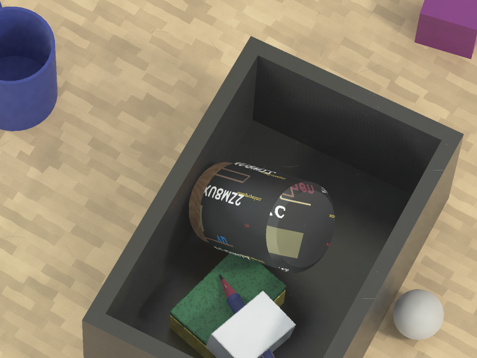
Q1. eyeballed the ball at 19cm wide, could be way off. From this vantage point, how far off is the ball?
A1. Depth: 222cm.

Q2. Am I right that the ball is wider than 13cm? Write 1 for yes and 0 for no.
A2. 0

